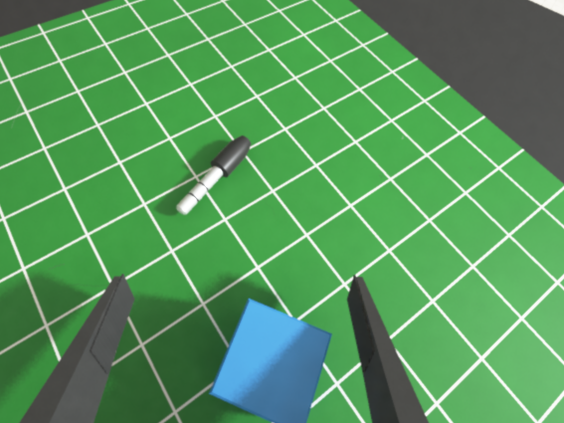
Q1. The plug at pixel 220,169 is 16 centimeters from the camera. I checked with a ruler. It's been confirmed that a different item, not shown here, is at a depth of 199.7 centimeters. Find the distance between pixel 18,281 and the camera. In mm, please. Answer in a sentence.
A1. The range from the camera to pixel 18,281 is 138 mm.

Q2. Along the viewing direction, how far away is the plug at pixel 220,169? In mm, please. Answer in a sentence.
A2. In camera coordinates, the plug at pixel 220,169 has a depth of 160 mm.

